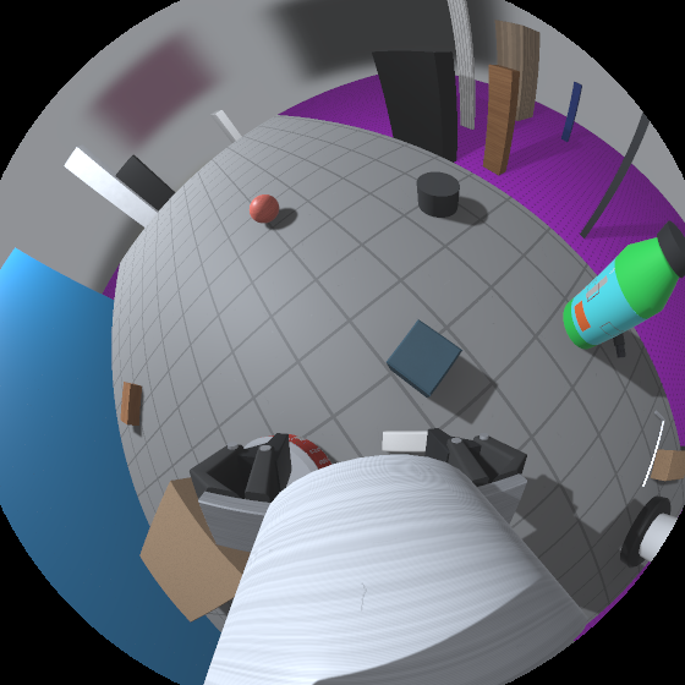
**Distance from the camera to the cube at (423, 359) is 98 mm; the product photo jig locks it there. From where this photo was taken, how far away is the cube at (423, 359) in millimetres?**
98 mm.

